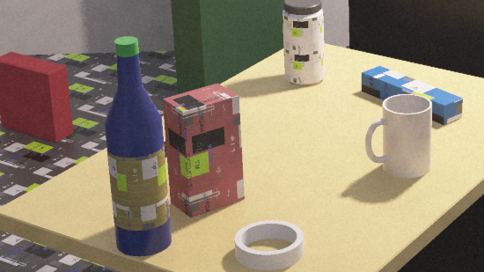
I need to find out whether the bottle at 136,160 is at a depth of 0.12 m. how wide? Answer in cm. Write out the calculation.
Distance ≈ 176.4 cm
Edges: (106, 148), (164, 143)
Span in pixels = √((164 − 106)² + (148 − 143)²) = 58 px
Focal length ≈ 1330 px
Real span = distance × span in pixels / focal length = 176.4 × 58 / 1330 = 7.7 cm
